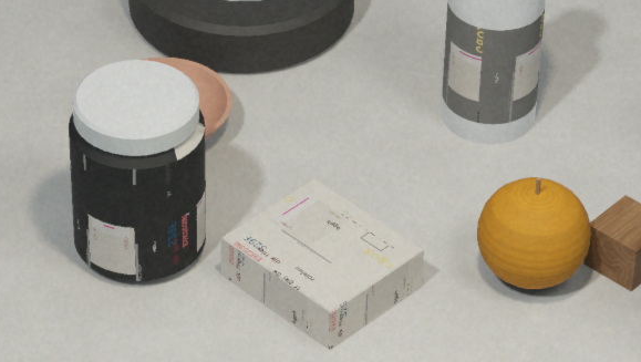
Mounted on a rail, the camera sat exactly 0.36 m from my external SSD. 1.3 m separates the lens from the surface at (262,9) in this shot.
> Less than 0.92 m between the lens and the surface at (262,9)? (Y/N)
N
